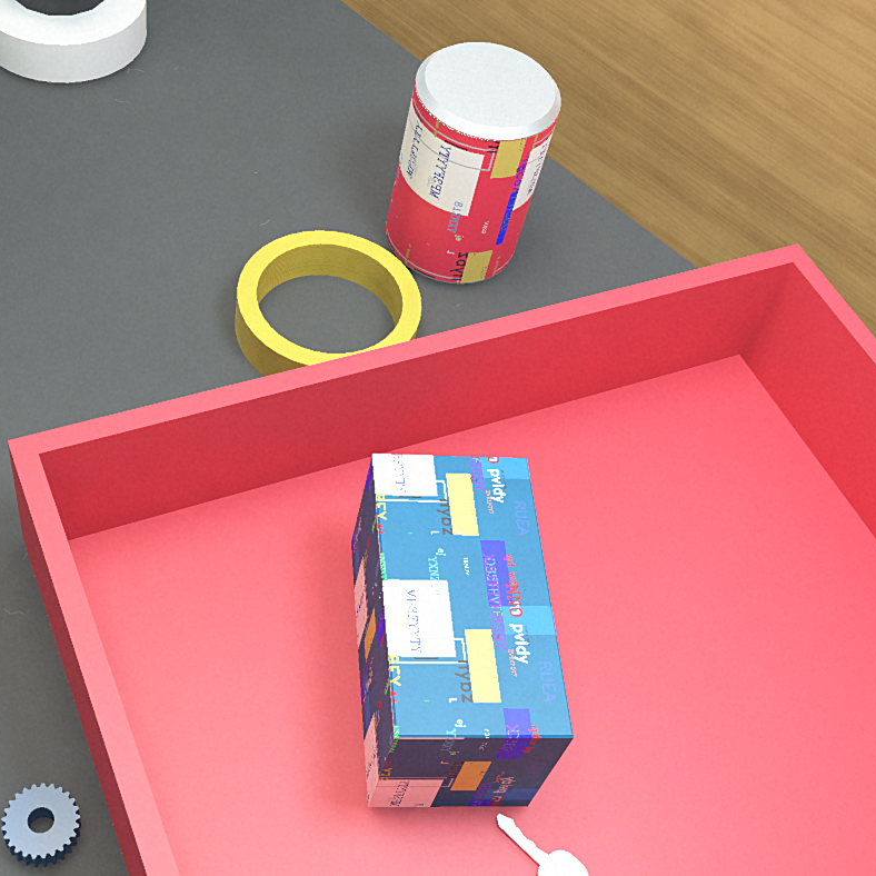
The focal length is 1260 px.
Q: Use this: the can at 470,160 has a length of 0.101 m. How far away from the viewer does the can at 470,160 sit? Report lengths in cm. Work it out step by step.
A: Physical size = 10.1 cm (your figure)
Edges: (449, 283), (497, 44)
Size in the image = sqrt((497 - 449)^2 + (283 - 44)^2) = 244 px
Distance = focal length * physical size / size in the image = 1260 * 10.1 / 244 = 52.2 cm
